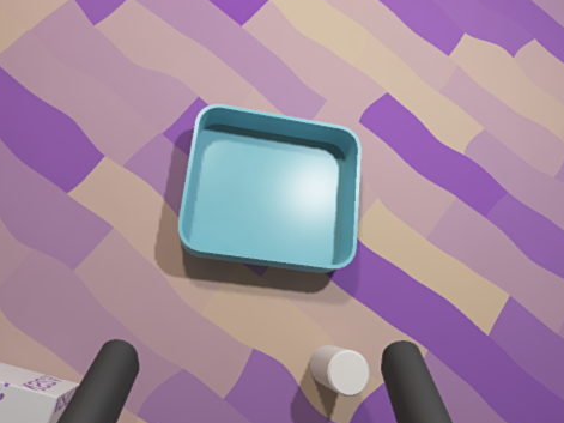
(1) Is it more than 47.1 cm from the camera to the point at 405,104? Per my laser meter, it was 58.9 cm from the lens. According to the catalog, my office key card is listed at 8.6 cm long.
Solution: Yes
